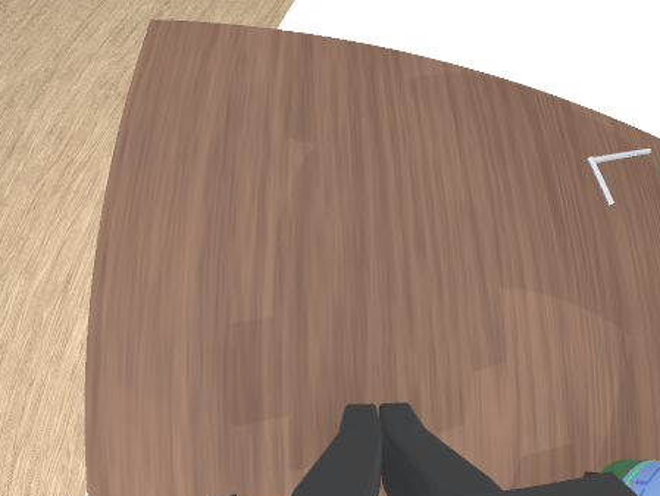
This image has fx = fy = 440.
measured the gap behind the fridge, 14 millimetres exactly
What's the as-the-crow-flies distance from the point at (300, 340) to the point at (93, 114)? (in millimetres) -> 1170
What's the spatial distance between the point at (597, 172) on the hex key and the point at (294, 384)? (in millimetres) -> 180
